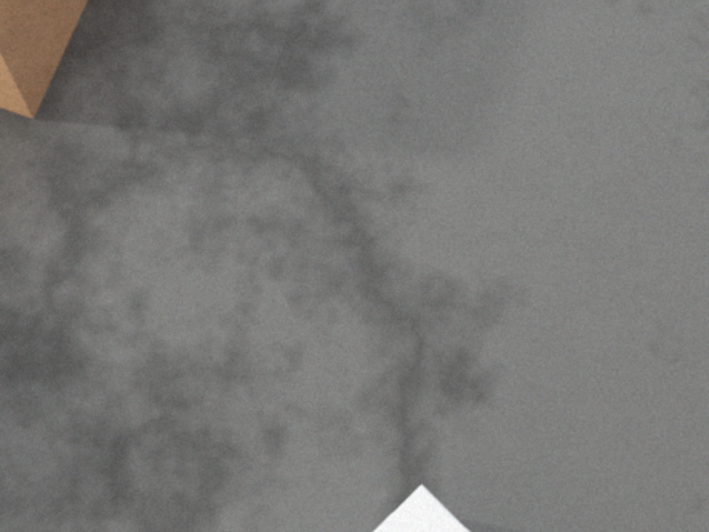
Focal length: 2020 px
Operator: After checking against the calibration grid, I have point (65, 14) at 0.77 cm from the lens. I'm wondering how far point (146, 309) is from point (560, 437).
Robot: I get 0.16 metres.
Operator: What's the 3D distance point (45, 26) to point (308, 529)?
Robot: Close to 0.21 metres.
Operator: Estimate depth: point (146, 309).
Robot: Point (146, 309) sits about 0.75 metres away.
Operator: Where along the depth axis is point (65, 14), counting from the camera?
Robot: I think there's been a mix-up: it looks like 0.77 metres, not 0.77 cm.
